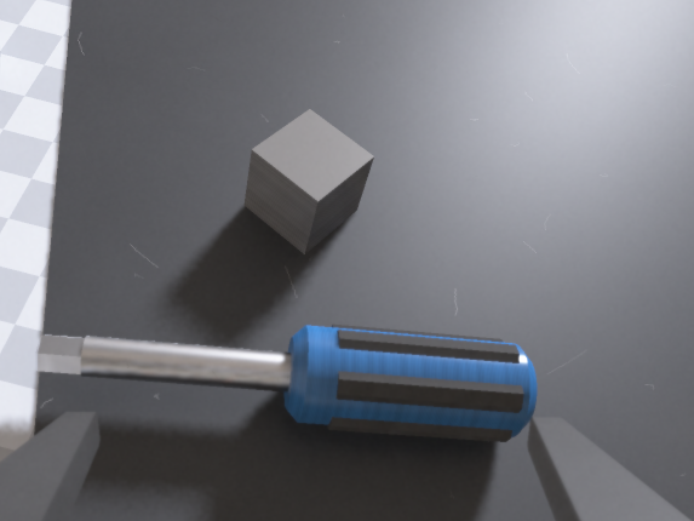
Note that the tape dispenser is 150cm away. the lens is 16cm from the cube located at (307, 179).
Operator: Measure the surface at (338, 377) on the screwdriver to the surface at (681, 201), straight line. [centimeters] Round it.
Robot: It comes to 12cm.
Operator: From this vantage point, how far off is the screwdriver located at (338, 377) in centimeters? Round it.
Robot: That's 14cm.
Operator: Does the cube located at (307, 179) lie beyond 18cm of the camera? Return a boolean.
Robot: False
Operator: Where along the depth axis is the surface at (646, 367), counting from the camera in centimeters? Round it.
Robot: It's 17cm away.
